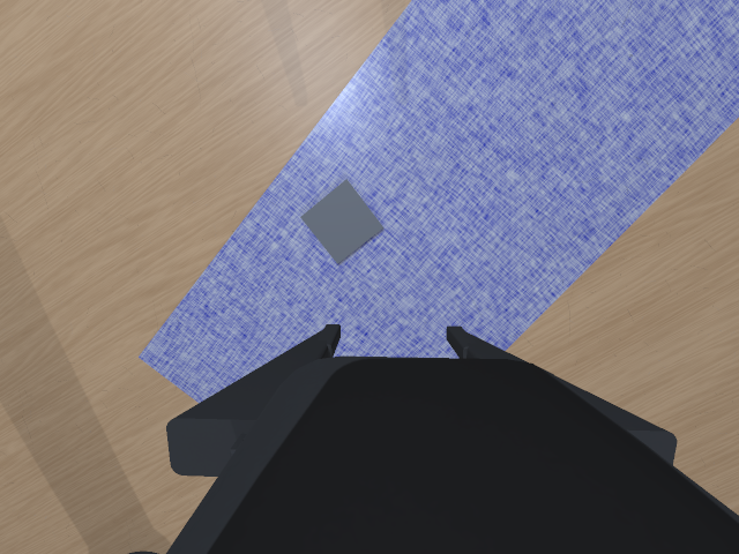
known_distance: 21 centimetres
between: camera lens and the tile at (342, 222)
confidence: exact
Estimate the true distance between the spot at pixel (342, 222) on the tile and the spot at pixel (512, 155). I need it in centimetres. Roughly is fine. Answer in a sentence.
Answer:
A straight line from the spot at pixel (342, 222) on the tile to the spot at pixel (512, 155) would be 14 centimetres long.
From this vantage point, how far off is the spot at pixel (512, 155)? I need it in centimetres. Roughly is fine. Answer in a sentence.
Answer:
In camera coordinates, the spot at pixel (512, 155) has a depth of 20 centimetres.
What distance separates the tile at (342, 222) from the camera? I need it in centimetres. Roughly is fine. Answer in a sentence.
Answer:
The camera sees the tile at (342, 222) at a depth of 21 centimetres.
